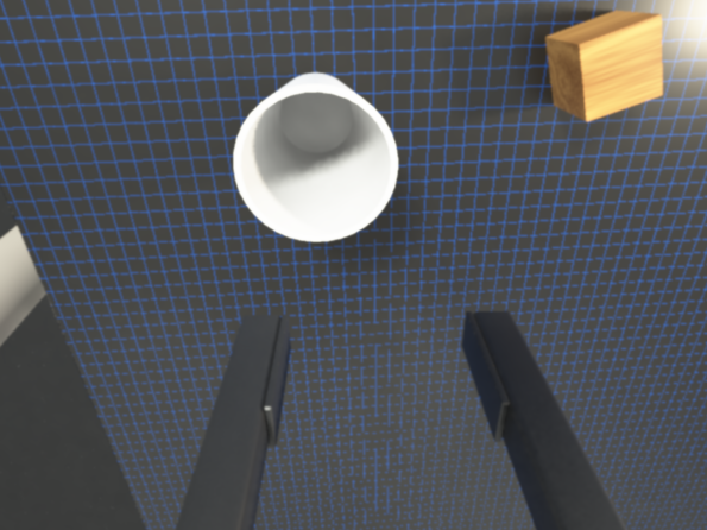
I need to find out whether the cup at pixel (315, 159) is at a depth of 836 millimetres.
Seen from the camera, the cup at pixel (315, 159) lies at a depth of 325 millimetres.
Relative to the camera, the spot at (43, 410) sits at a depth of 1669 millimetres.
